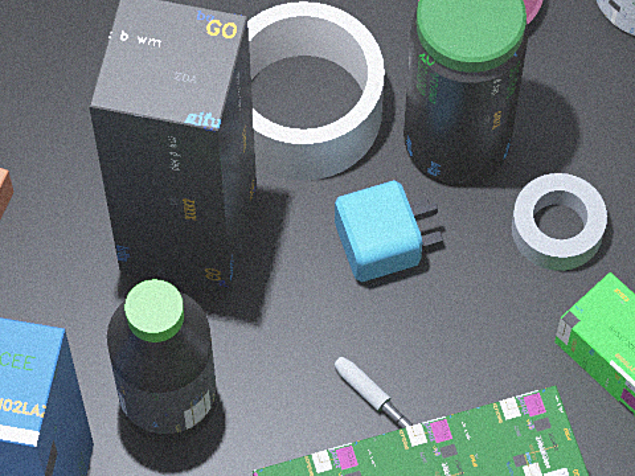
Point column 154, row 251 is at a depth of 1.3 m.
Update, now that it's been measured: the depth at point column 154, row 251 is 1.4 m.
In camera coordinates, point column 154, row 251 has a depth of 1.4 m.
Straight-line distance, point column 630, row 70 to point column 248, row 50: 0.3 m.
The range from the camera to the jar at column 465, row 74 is 1.3 m.
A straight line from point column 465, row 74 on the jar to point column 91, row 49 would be 0.3 m long.
